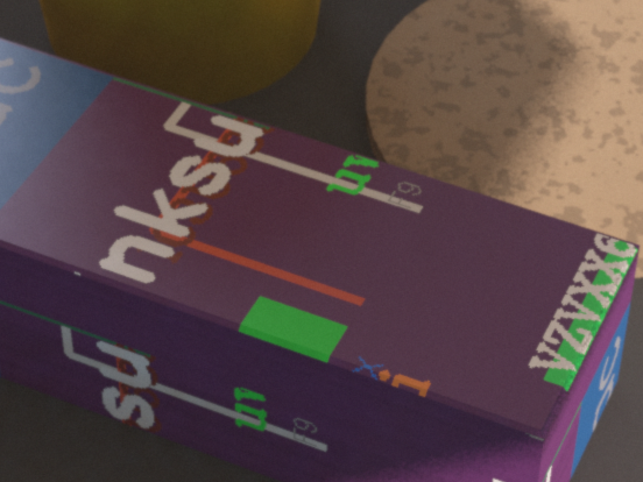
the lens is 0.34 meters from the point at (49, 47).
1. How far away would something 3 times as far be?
1.02 meters.
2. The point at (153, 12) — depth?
0.312 meters.
